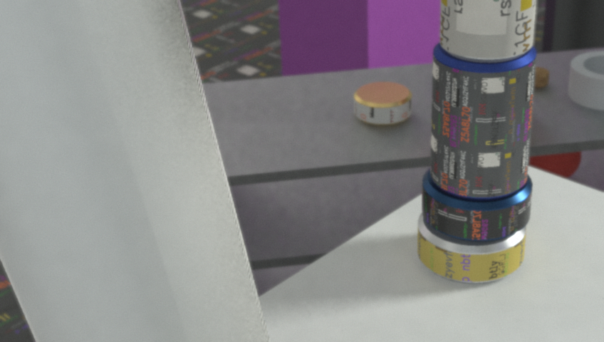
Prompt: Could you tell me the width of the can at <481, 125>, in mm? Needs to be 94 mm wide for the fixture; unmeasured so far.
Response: 72

